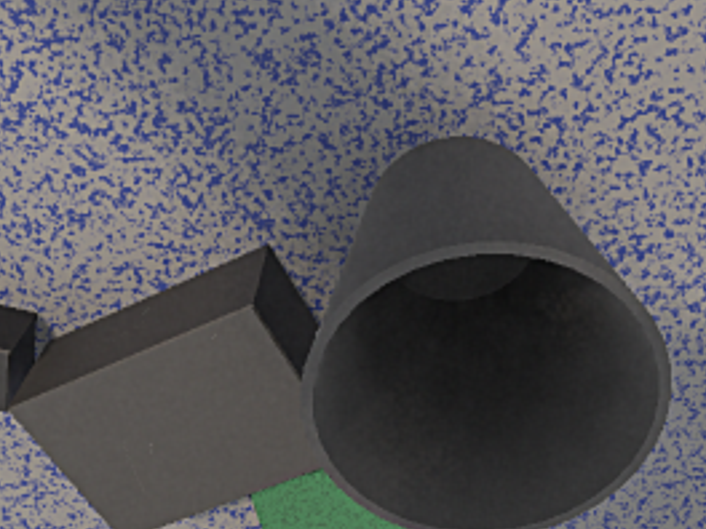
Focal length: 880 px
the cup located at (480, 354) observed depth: 0.288 m
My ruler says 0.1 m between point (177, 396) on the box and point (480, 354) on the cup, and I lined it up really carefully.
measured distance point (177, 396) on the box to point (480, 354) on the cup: 0.1 m
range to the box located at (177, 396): 0.287 m
